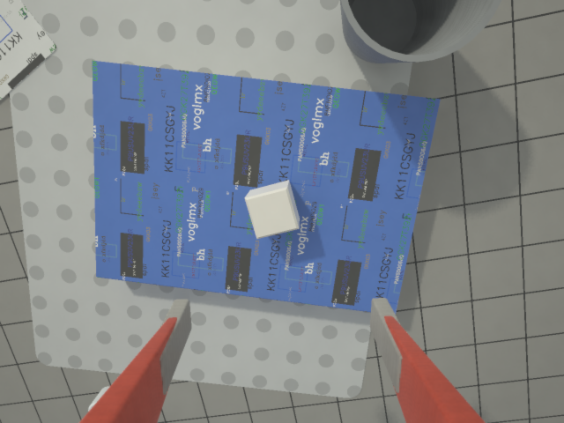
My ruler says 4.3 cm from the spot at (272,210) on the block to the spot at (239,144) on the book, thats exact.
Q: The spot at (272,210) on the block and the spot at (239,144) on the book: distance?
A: 4.3 cm.
